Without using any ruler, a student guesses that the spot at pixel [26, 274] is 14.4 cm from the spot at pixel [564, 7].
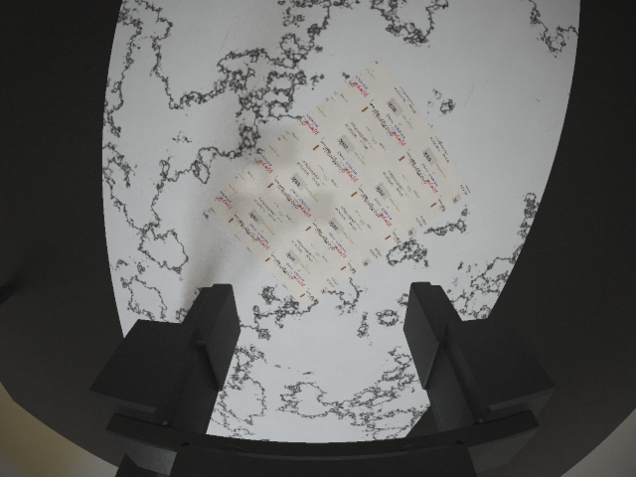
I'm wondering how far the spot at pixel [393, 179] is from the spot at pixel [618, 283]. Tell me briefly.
Somewhere around 190.2 cm.
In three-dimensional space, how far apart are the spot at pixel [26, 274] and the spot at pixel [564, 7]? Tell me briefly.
The distance is about 270.9 cm.
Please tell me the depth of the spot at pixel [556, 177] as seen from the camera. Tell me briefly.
Somewhere near 96.3 cm.
